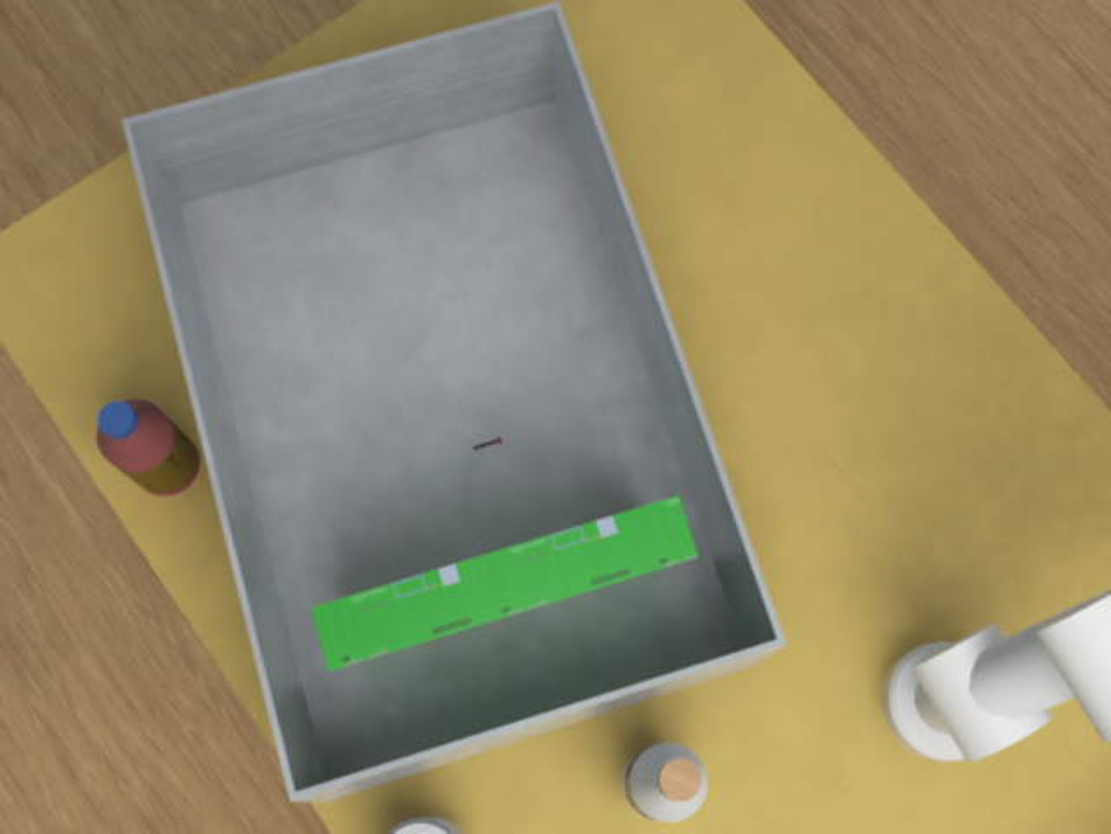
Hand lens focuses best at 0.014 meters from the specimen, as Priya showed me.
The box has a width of 0.05 meters.
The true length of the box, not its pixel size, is 0.29 meters.
